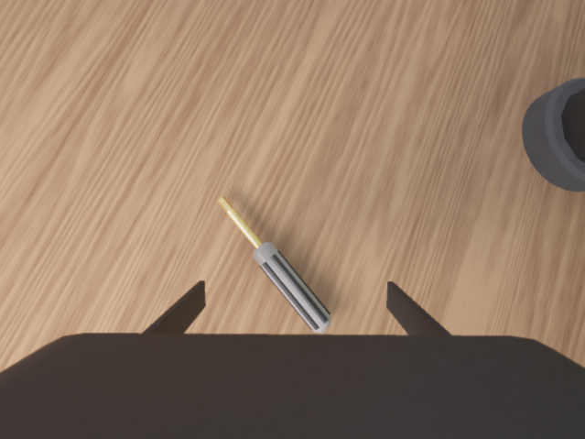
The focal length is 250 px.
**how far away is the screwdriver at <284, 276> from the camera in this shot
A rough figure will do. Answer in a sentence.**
The camera sees the screwdriver at <284, 276> at a depth of 6 in.

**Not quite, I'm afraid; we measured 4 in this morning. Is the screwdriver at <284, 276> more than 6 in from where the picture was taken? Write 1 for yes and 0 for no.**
0

